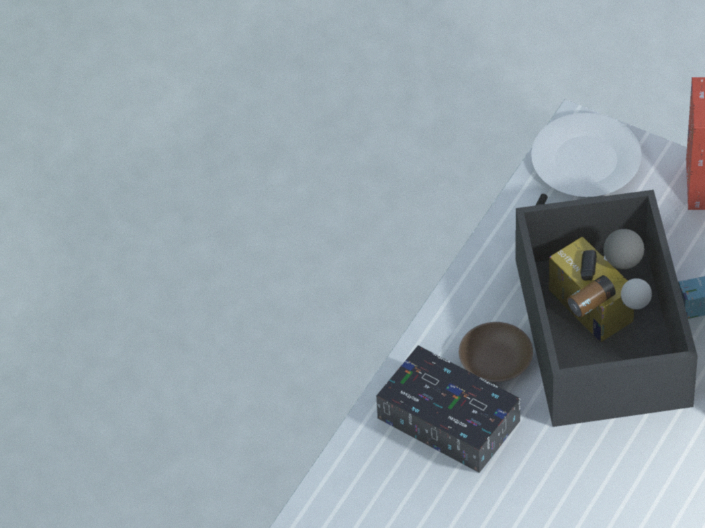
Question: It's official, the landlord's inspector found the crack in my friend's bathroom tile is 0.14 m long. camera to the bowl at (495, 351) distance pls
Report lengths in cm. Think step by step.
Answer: True size ≈ 10.0 cm
Edges: (464, 335), (527, 366)
Size in pixels = √((527 − 464)² + (366 − 335)²) = 70 px
Focal length ≈ 2990 px
Depth = focal length × true size ÷ size in pixels = 2990 × 10.0 ÷ 70 = 427.1 cm
